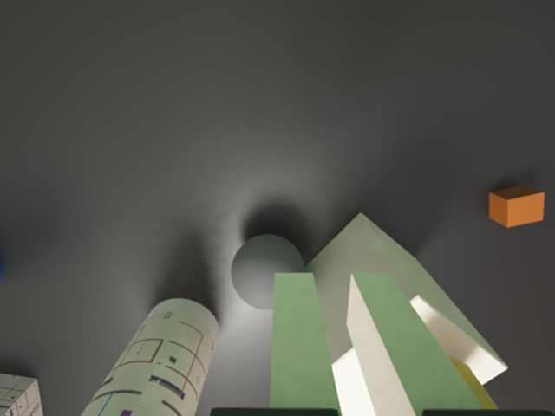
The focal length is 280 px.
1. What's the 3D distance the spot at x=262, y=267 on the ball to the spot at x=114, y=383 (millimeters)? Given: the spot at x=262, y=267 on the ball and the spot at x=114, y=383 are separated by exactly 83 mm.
83
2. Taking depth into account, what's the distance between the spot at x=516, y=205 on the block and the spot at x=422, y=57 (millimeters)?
84
